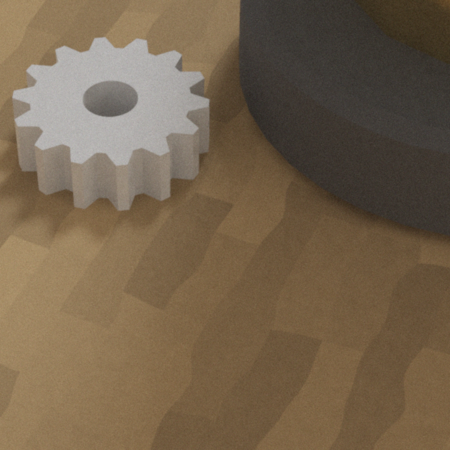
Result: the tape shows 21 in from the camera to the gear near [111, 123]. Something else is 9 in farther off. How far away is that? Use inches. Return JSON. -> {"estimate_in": 30}
